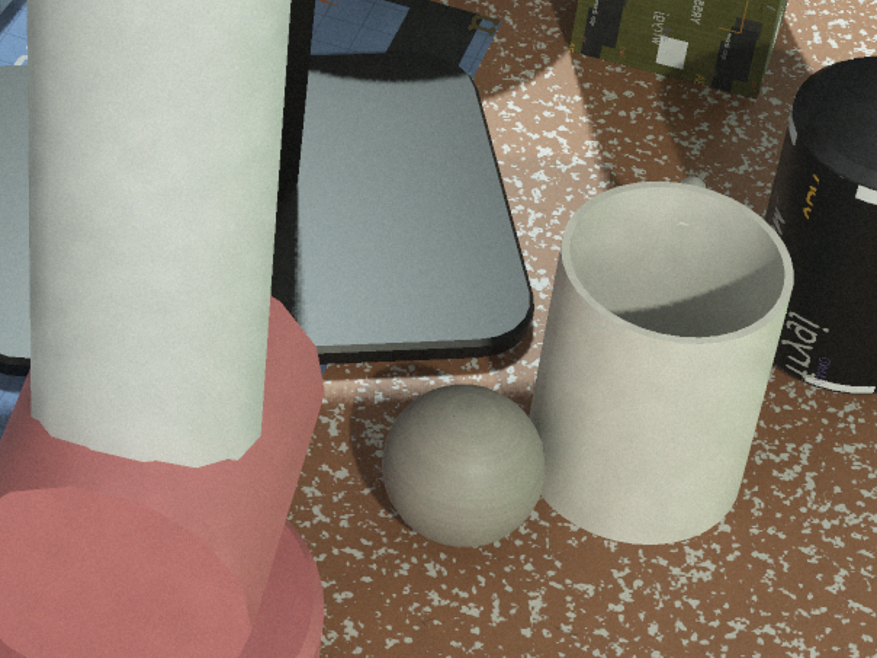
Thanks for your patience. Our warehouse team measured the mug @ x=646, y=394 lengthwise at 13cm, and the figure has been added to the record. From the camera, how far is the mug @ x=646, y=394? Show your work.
Physical size = 13.0 cm (as stated)
Endpoints: (605, 536), (699, 179)
Apparent size = sqrt((699 - 605)**2 + (536 - 179)**2) = 369 px
Focal length ~ 2850 px
Distance = focal length * physical size / apparent size = 2850 * 13.0 / 369 = 100.4 cm
